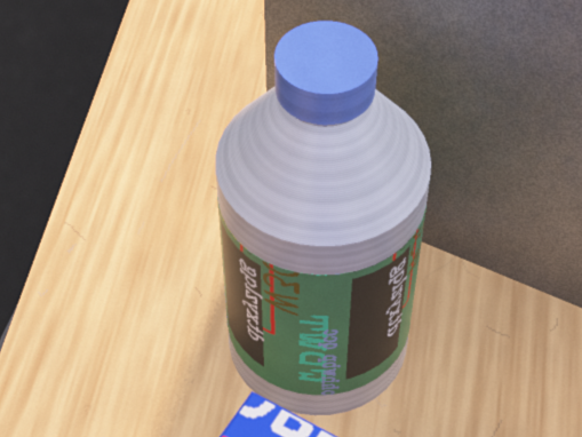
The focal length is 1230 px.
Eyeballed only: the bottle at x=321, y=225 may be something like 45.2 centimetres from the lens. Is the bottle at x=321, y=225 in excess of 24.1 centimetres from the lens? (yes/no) Yes
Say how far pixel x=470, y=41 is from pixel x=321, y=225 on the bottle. About 8.9 centimetres
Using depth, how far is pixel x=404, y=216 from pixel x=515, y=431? About 11.6 centimetres
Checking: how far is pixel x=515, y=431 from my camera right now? About 44.8 centimetres
